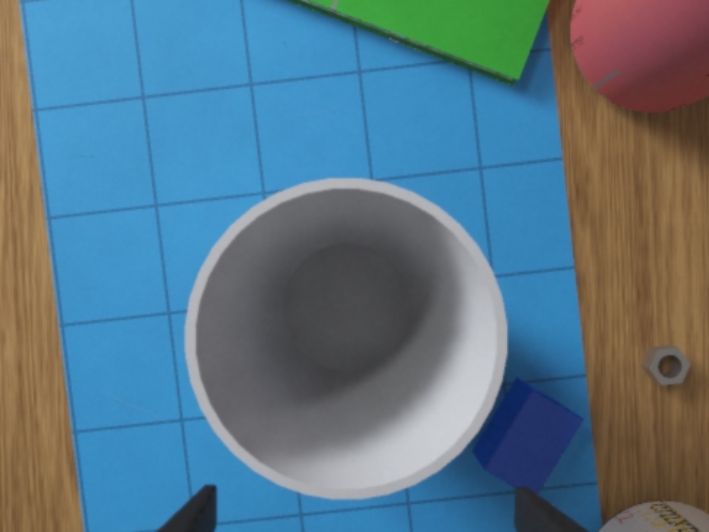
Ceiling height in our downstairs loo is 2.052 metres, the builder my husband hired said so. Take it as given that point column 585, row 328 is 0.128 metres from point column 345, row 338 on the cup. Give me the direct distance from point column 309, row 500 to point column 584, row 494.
0.147 metres

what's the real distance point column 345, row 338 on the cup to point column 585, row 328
0.128 metres

